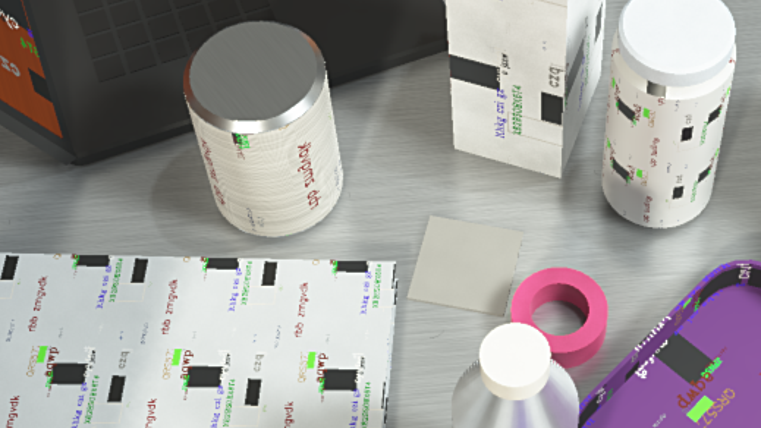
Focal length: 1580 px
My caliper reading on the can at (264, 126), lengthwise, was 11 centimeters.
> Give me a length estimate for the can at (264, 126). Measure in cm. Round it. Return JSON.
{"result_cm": 11}
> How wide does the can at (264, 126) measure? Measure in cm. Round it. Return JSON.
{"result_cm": 6}
